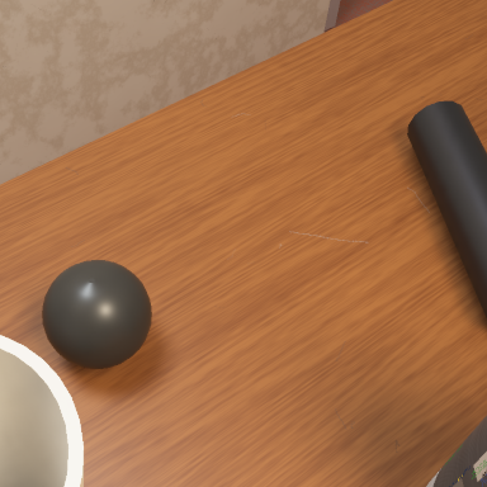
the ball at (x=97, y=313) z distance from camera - 8.5 inches.
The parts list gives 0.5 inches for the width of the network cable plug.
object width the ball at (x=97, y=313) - 1.5 inches.
